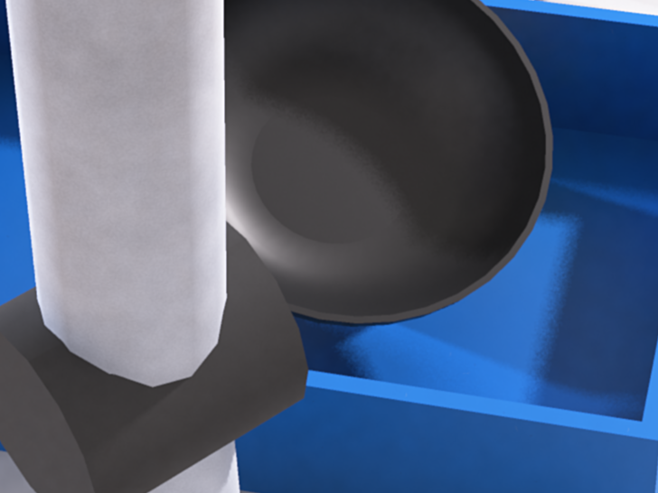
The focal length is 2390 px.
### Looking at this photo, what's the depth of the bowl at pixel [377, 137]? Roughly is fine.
about 107 cm

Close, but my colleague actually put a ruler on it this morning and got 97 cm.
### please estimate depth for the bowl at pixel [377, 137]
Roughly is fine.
97 cm

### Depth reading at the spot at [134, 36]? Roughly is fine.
about 60 cm

